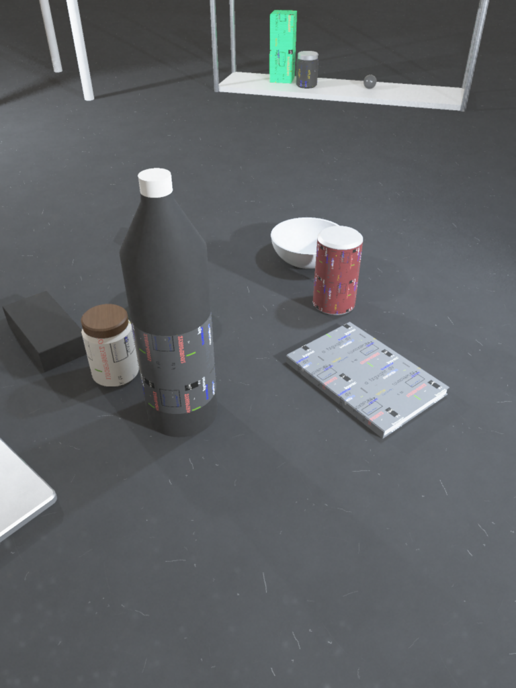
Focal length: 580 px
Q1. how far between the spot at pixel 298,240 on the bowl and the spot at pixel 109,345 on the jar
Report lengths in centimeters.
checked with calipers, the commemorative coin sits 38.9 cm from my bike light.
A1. Roughly 45.9 cm.

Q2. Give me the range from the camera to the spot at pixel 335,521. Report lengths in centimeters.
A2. 60.7 cm.

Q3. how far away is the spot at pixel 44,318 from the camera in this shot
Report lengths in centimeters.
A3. The camera is 83 cm from the spot at pixel 44,318.

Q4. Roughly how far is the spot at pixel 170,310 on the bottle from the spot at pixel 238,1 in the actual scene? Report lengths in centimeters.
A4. I'd say 316.9 cm.

